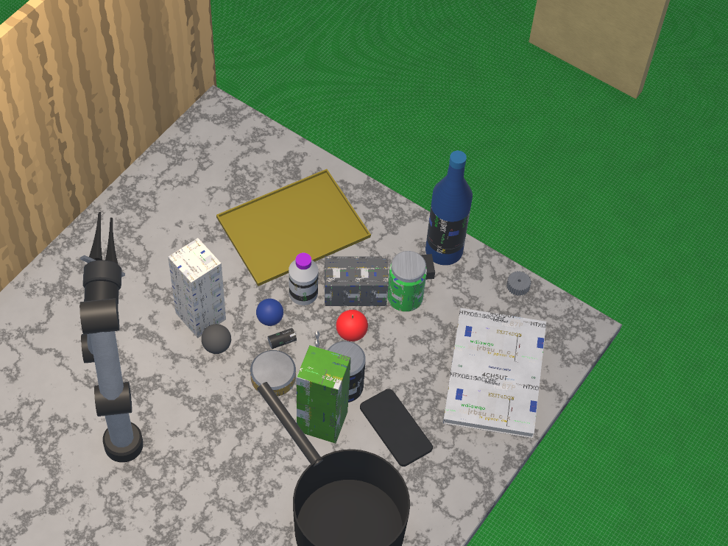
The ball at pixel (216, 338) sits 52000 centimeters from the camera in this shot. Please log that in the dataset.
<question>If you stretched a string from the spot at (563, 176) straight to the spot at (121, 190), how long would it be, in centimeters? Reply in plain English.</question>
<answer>They're about 153 centimeters apart.</answer>
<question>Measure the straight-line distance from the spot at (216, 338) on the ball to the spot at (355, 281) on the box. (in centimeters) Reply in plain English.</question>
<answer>It's about 29 centimeters.</answer>
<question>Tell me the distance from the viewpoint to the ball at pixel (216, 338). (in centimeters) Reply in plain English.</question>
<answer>It looks closer to 266 centimeters, so I'd double-check that 52000 centimeters.</answer>
